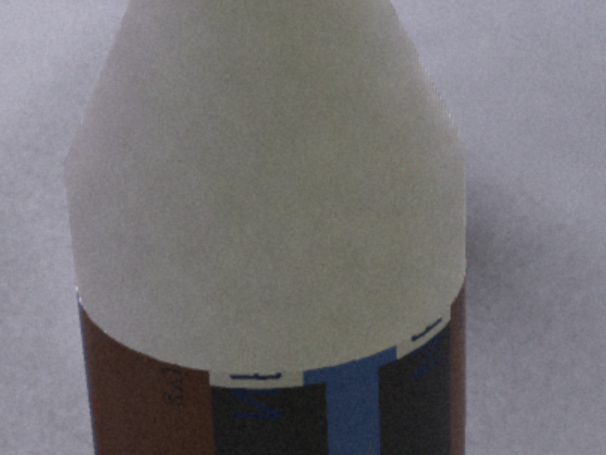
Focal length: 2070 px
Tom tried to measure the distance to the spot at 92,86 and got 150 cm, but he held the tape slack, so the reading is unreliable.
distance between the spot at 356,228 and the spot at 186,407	4 cm
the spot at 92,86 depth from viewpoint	66.6 cm
